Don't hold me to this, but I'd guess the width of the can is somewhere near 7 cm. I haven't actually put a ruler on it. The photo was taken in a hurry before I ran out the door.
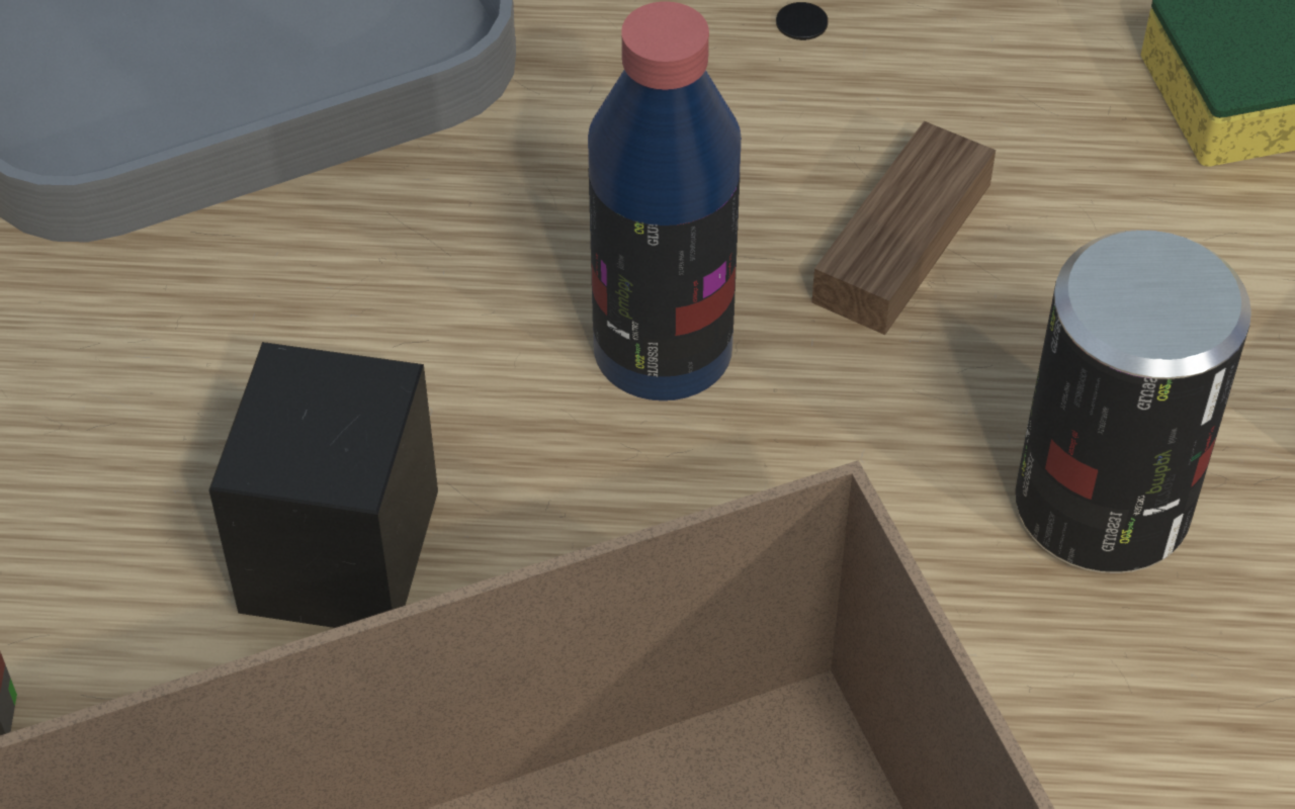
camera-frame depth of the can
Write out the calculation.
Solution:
Real span ≈ 6.4 cm
Edge pixels: (1038, 375), (1218, 428)
Span in pixels = √((1218 − 1038)² + (428 − 375)²) = 188 px
Focal length ≈ 2440 px
Depth = focal length × real span / span in pixels = 2440 × 6.4 / 188 = 83.1 cm
